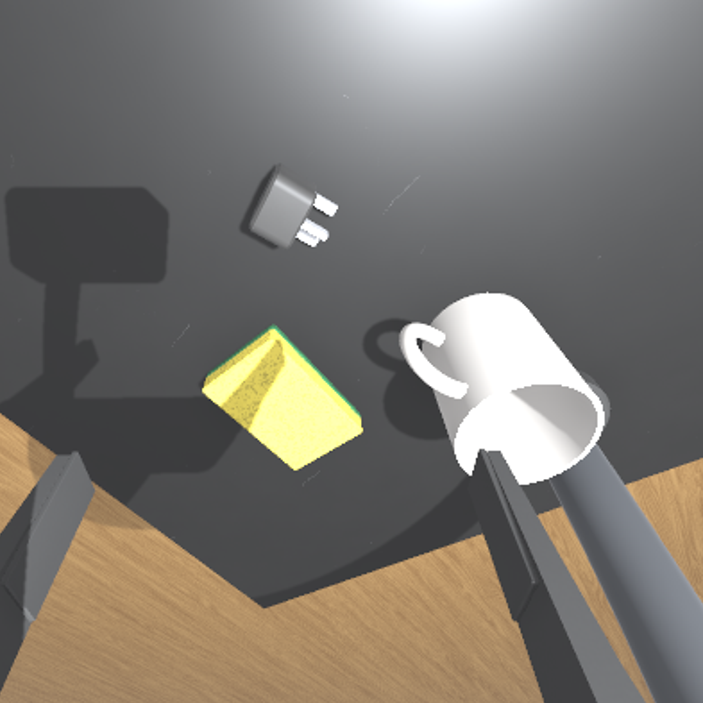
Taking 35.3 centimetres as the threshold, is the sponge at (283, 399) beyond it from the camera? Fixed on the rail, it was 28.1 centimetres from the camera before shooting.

no

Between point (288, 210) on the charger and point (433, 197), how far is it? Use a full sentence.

The straight-line distance between point (288, 210) on the charger and point (433, 197) is 7.5 centimetres.

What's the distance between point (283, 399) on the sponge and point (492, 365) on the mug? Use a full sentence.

The Euclidean distance from point (283, 399) on the sponge to point (492, 365) on the mug measures 12.2 centimetres.

